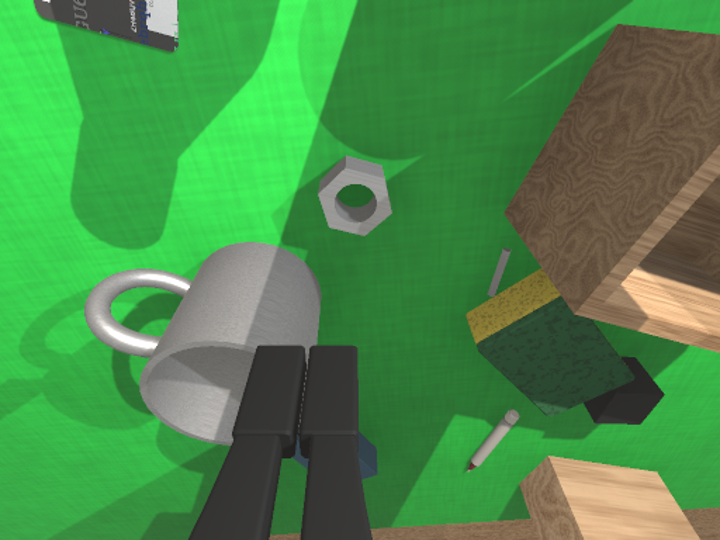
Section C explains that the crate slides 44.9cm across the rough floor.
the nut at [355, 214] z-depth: 19.9cm
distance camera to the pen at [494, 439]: 32.2cm
